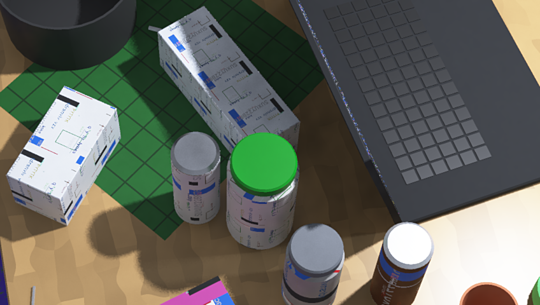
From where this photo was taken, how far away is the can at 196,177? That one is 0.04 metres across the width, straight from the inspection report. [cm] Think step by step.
Physical span ~ 4.0 cm (given)
Edge pixels: (172, 178), (220, 178)
Span in the image = 220 - 172 = 48 px
Focal length ~ 1200 px
Depth = focal length * physical span / span in the image = 1200 * 4.0 / 48 = 100.0 cm
